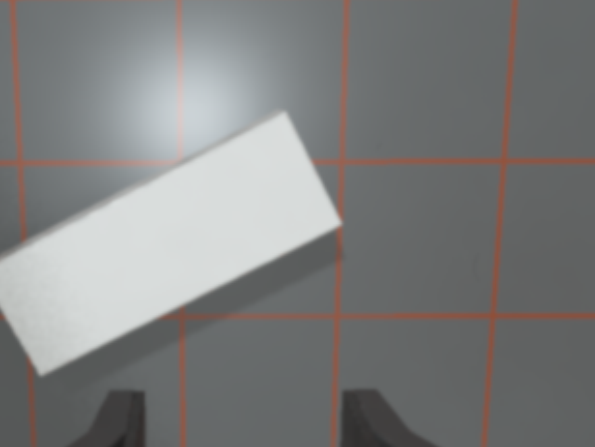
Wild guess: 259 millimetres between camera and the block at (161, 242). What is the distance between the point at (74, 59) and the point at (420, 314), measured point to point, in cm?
15.8 cm
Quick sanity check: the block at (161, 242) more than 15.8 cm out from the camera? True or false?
true
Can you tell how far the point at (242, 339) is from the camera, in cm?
25.1 cm
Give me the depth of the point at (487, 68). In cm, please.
24.3 cm
